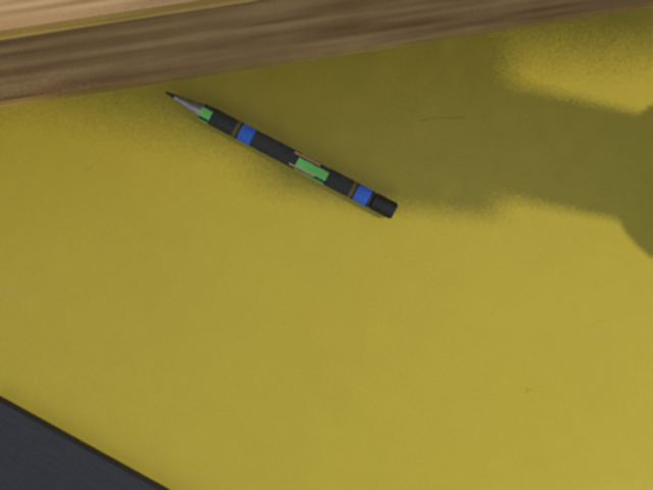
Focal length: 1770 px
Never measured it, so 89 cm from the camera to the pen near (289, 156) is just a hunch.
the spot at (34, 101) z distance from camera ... 87.2 cm
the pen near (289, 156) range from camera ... 86.5 cm
